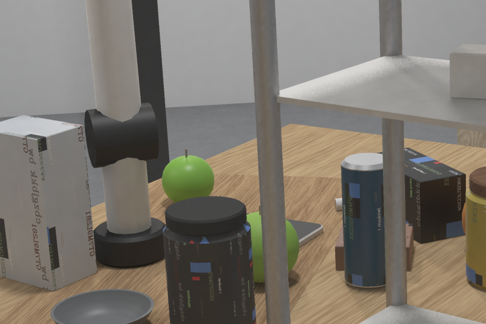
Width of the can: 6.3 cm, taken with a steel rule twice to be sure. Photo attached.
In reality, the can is 6.3 cm wide.
